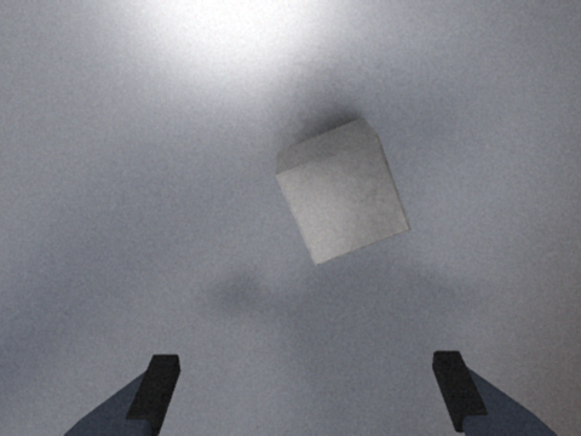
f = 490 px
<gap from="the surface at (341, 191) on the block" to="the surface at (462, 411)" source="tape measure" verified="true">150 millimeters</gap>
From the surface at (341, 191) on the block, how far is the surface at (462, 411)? 150 millimeters.
